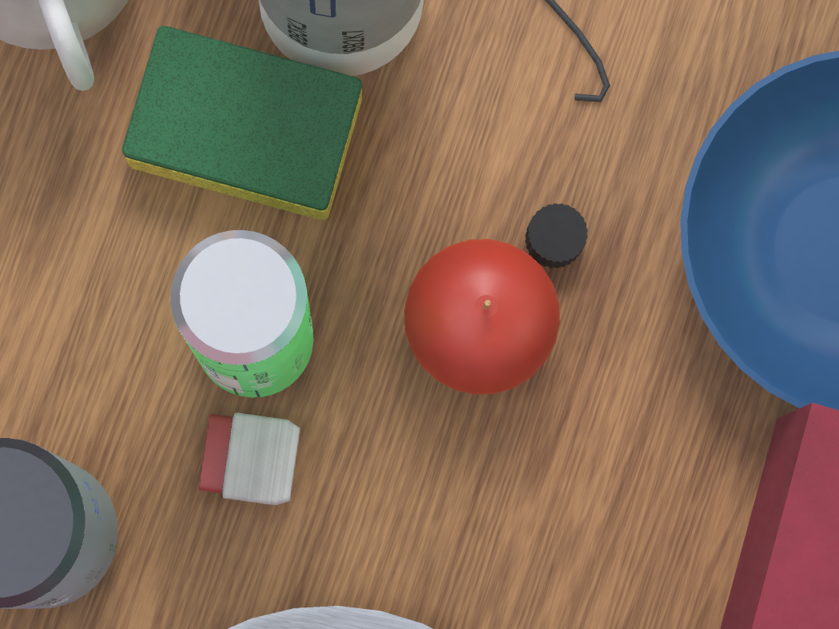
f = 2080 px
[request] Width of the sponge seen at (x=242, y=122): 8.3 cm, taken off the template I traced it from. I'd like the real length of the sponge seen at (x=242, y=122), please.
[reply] 12.3 cm
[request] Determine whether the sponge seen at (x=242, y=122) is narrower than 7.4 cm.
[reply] no
